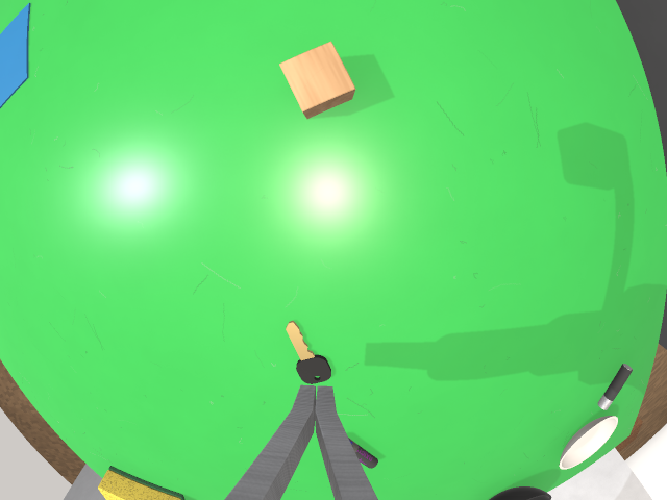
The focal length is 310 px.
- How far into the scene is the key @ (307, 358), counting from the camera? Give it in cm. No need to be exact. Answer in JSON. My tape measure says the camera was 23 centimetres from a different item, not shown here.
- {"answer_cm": 17}
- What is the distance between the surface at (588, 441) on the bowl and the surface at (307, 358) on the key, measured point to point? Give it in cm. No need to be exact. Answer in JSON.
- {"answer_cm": 36}
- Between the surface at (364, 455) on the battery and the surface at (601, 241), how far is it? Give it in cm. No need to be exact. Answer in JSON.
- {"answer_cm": 23}
